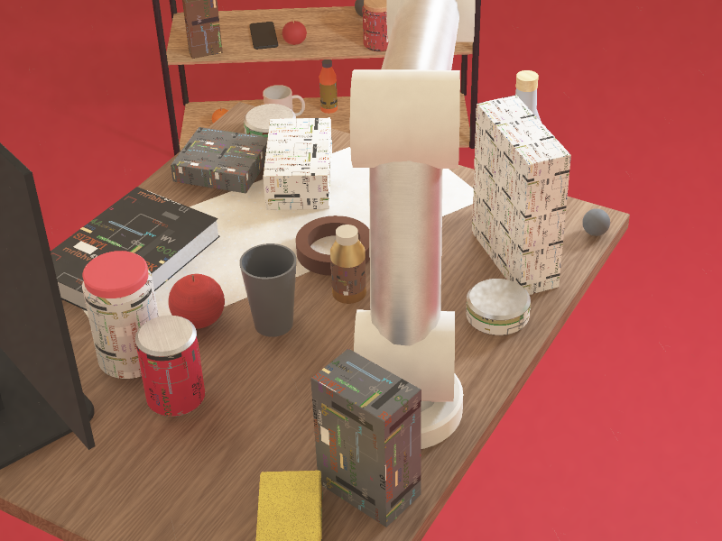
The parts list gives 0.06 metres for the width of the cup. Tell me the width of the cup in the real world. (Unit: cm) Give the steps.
Physical size ≈ 6.0 cm (your figure)
No estimate is needed, so the answer is 6.0 cm.
